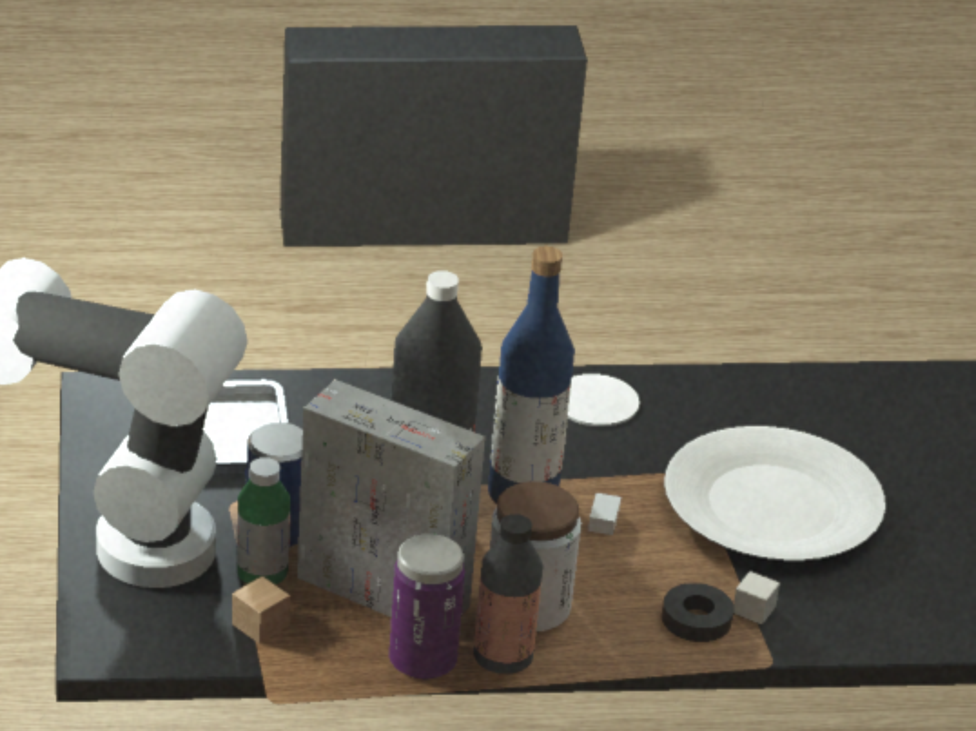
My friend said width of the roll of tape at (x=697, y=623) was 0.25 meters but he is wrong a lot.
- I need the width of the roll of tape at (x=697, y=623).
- 0.07 meters
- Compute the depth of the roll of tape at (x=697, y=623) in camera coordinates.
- 2.64 meters
